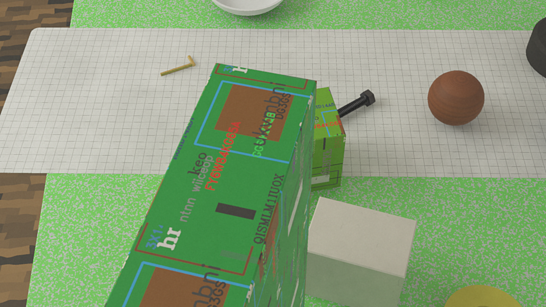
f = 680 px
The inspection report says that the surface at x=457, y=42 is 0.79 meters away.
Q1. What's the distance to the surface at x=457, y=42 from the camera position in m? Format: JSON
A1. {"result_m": 0.79}

